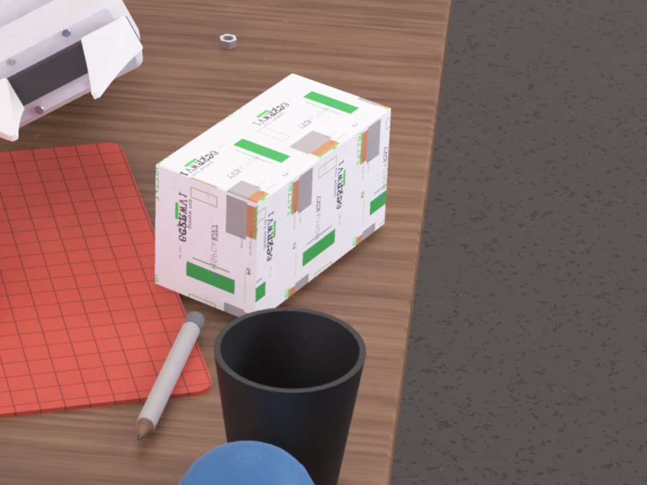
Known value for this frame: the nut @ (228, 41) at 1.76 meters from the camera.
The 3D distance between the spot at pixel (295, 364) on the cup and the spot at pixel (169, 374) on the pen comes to 0.09 meters.
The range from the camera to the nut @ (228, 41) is 1.76 meters.
